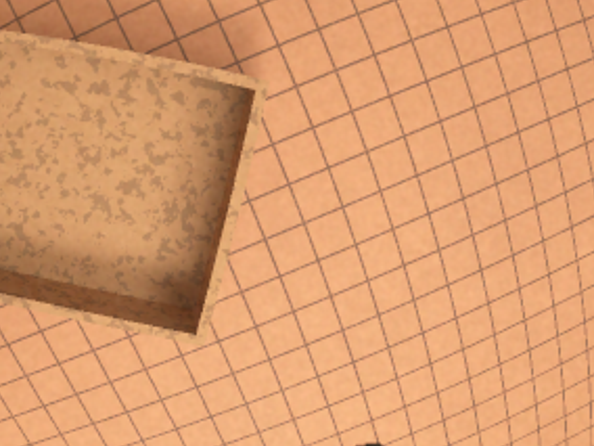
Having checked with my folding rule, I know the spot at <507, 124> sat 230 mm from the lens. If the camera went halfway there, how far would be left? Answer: That would be 115 mm.
